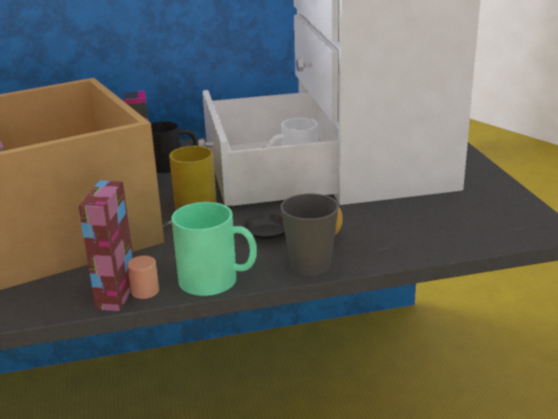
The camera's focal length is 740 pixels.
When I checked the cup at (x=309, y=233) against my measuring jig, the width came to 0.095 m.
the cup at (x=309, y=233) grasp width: 0.095 m
